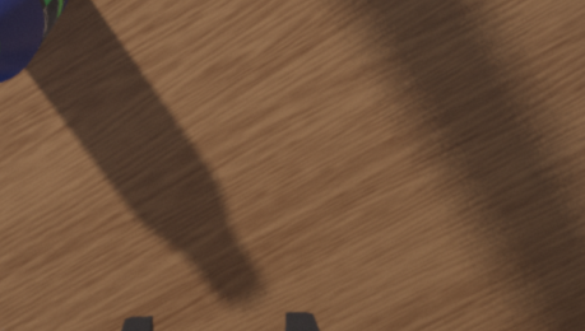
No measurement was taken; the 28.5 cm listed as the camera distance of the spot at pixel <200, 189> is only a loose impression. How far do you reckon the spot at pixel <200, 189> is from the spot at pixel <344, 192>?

8.4 cm.

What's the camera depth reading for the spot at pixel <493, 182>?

45.6 cm.

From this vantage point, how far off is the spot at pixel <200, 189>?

43.6 cm.

